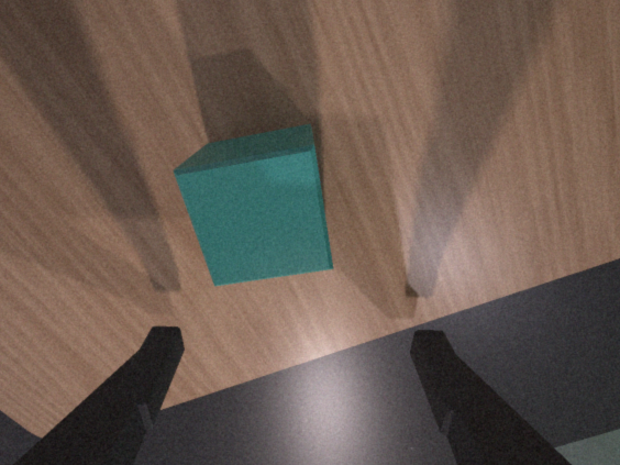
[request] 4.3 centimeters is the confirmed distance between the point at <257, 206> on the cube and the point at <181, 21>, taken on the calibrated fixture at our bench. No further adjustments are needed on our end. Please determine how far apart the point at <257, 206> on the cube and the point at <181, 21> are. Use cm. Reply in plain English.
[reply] It's 4.3 centimeters, as stated.
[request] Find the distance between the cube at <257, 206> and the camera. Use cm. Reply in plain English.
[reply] 5.9 centimeters from the camera.
